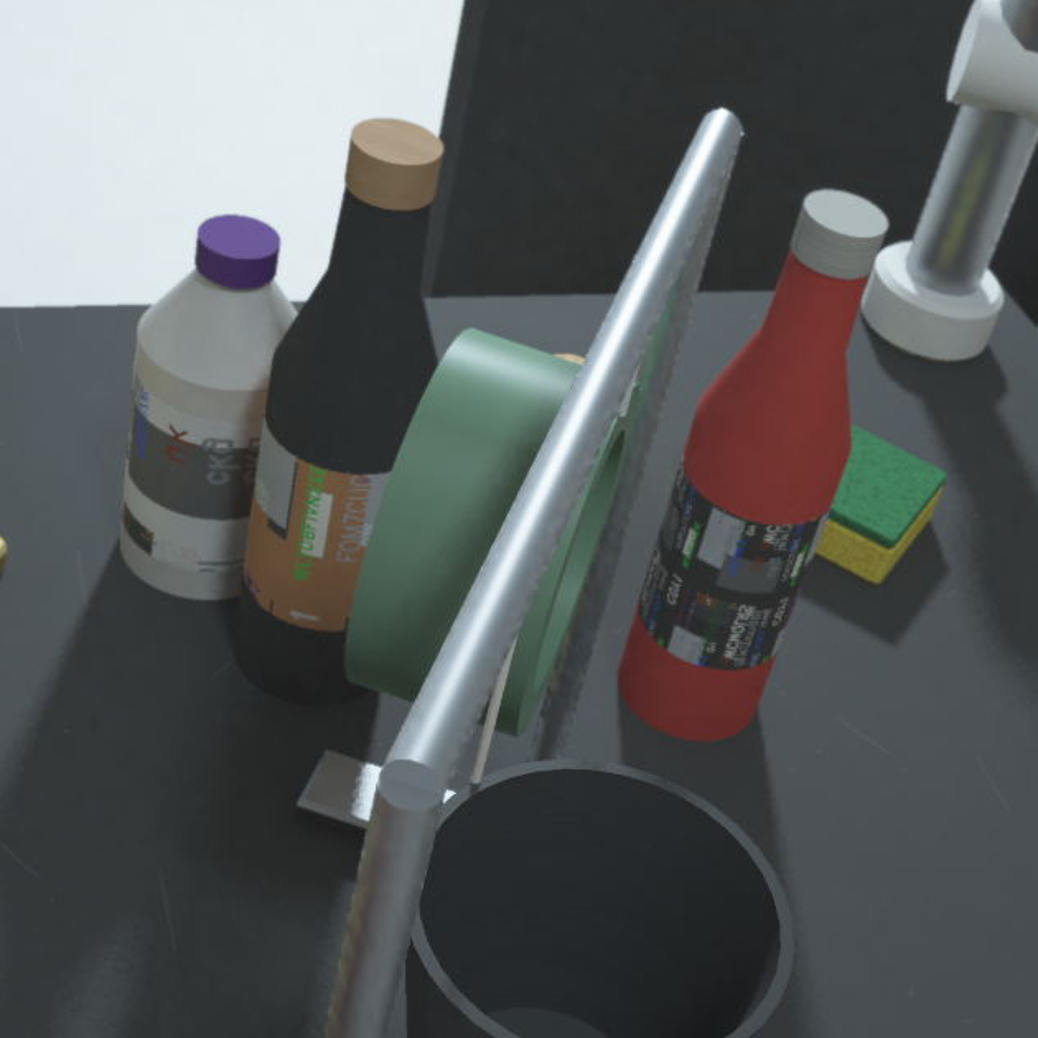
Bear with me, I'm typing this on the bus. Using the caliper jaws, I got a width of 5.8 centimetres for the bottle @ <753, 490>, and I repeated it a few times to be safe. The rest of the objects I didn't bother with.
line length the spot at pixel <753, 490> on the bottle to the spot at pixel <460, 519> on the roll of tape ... 23.9 centimetres.
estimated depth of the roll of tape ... 48.8 centimetres.
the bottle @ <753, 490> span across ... 5.8 centimetres.
